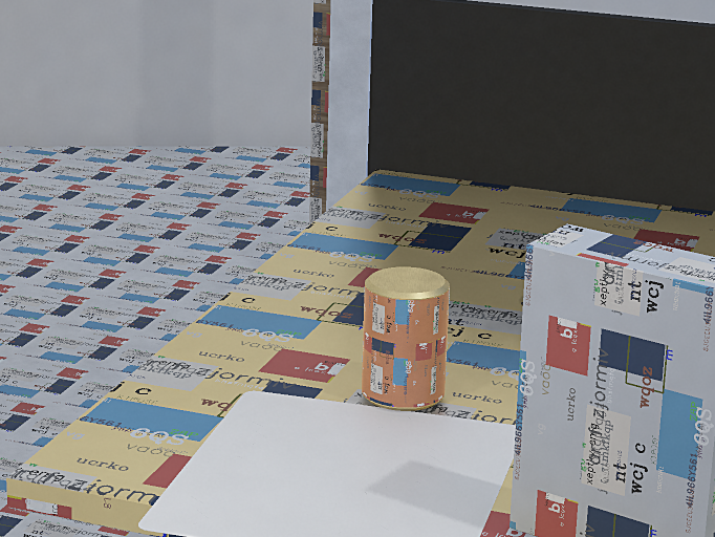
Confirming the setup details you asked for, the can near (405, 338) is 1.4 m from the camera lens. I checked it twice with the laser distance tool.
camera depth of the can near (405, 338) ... 1.4 m
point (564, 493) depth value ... 1.22 m
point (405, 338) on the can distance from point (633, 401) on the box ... 0.27 m
